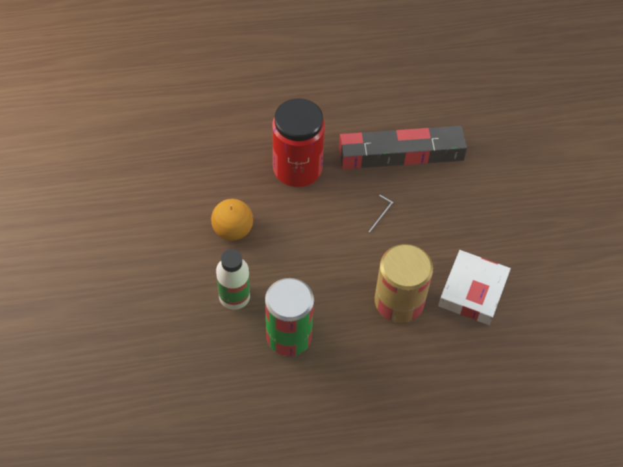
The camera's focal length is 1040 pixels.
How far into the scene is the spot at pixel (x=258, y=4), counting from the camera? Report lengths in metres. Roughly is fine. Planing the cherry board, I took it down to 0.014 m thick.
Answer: About 1.9 m.
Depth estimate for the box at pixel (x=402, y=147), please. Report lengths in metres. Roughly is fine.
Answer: About 1.7 m.
